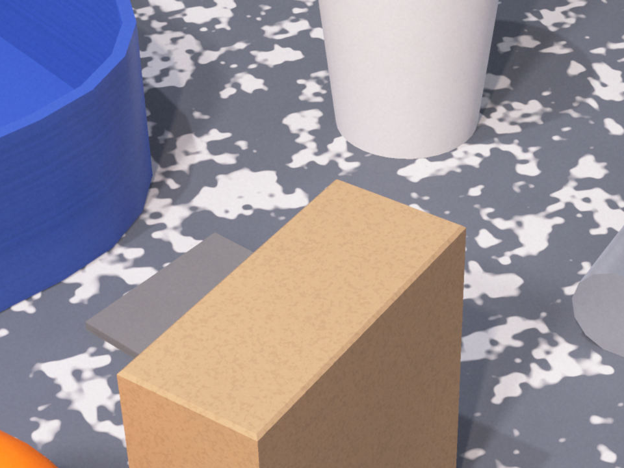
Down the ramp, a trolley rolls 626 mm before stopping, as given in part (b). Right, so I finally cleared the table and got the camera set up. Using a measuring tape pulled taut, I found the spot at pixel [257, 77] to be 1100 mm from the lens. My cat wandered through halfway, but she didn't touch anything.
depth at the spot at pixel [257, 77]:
1100 mm
